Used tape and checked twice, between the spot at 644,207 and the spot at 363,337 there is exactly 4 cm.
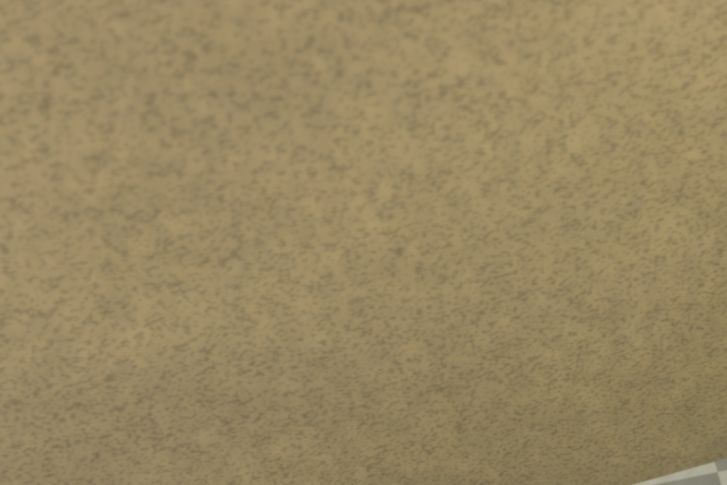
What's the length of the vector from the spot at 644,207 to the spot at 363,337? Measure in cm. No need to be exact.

4 cm.

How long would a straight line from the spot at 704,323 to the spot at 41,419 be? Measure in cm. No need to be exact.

10 cm.

